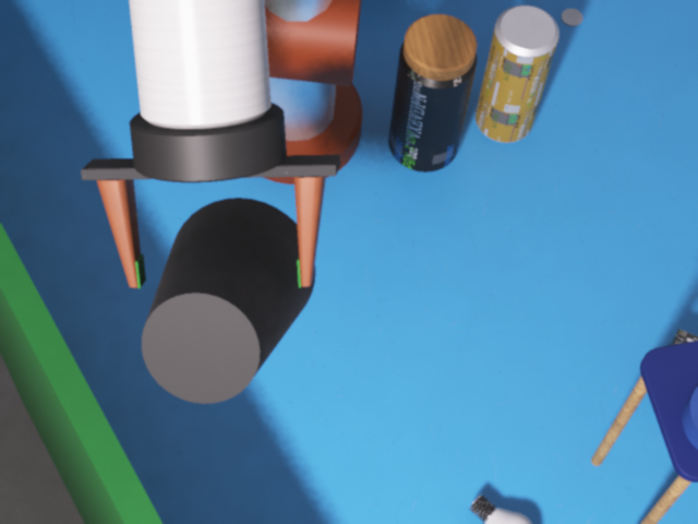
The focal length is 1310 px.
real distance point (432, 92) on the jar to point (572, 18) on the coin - 10in
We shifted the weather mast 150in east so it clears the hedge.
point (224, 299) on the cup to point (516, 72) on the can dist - 21in
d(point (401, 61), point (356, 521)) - 14in
